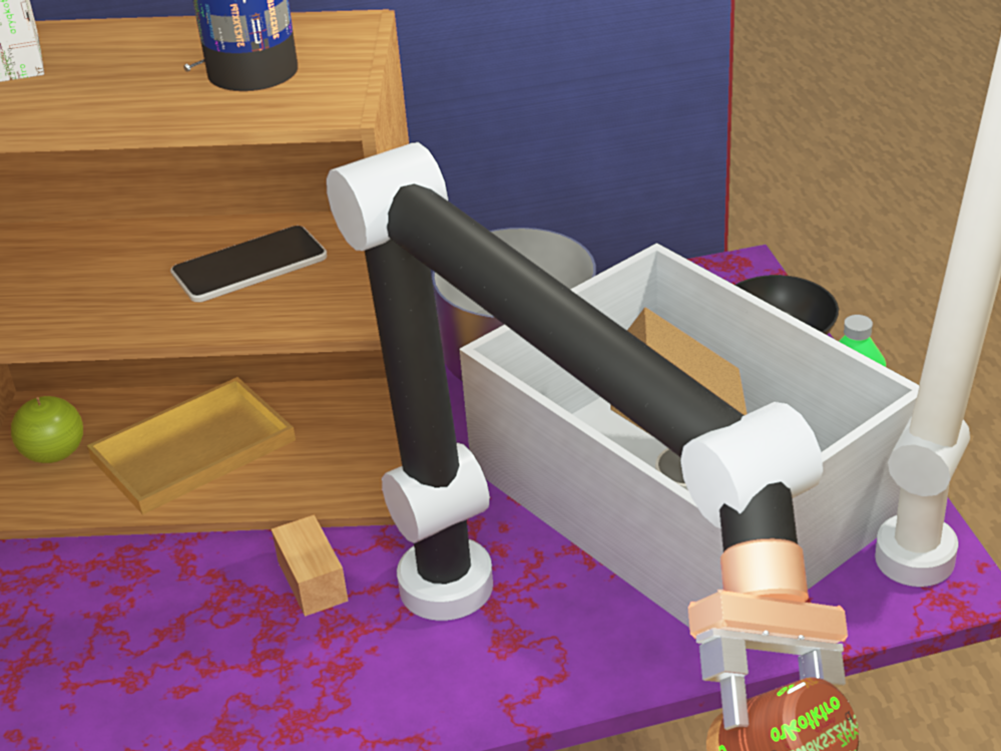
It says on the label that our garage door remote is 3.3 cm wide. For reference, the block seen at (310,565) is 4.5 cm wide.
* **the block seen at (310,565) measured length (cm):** 8.4
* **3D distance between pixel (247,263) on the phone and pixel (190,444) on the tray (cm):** 21.8
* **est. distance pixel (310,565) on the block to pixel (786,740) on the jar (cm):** 57.5
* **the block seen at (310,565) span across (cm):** 4.5
